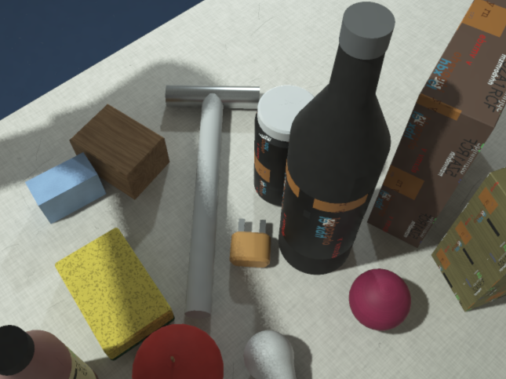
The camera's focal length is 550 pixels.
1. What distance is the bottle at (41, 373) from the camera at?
382mm
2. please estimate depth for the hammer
583mm
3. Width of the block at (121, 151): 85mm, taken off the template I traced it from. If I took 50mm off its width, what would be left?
35mm
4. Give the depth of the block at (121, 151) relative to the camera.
536mm
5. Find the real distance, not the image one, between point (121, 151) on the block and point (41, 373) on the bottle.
237mm
